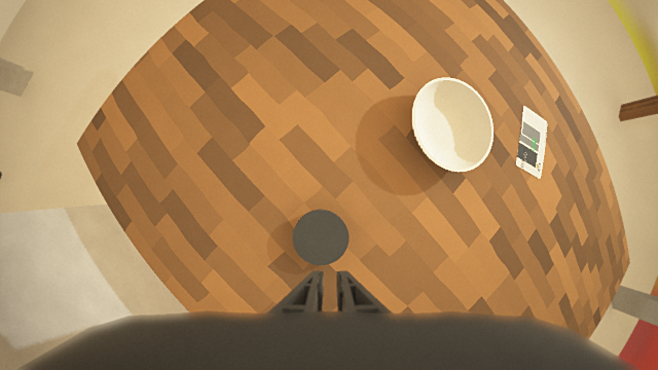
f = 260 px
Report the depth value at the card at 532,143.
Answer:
10.4 inches.
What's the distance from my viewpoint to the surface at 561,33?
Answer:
47.5 inches.
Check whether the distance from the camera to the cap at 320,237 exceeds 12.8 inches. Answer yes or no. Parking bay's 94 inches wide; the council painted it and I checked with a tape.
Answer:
No.
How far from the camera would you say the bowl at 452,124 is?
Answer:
10 inches.
